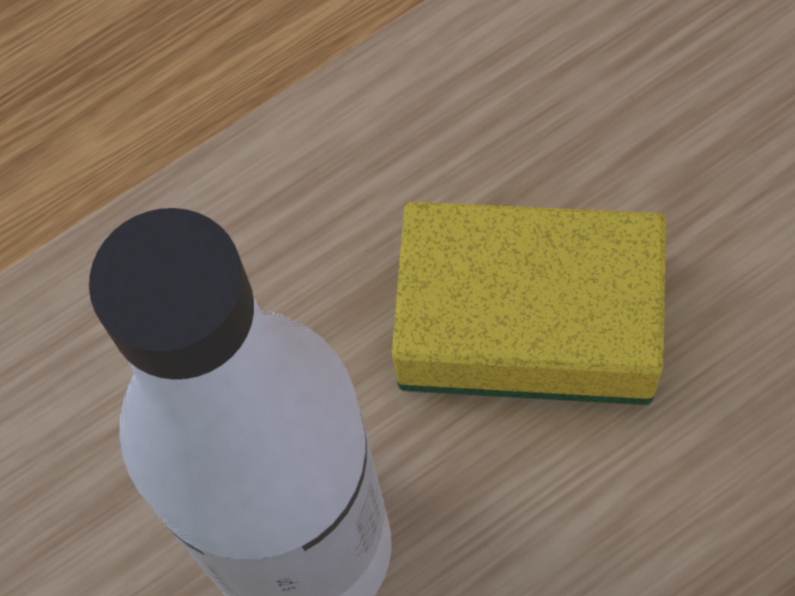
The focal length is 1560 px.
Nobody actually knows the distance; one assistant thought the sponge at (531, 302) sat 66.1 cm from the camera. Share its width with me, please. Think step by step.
Distance from the camera: about 50.6 cm
Edge pixels: (397, 294), (663, 309)
Span in the image = sqrt((663 - 397)^2 + (309 - 294)^2) = 266 px
True span = distance from the camera * span in the image / focal length = 50.6 * 266 / 1560 = 8.6 cm
